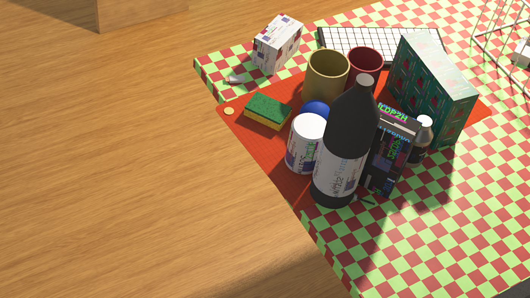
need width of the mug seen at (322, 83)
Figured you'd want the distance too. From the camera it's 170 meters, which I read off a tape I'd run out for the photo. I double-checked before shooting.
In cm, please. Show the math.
170 meters can't be right, so I'll go by the picture.
Distance ≈ 150.3 cm
Opposite edges: (305, 73), (345, 81)
Span in pixels = √((345 − 305)² + (81 − 73)²) = 41 px
Focal length ≈ 720 px
Actual span = distance × span in pixels / focal length = 150.3 × 41 / 720 = 8.6 cm
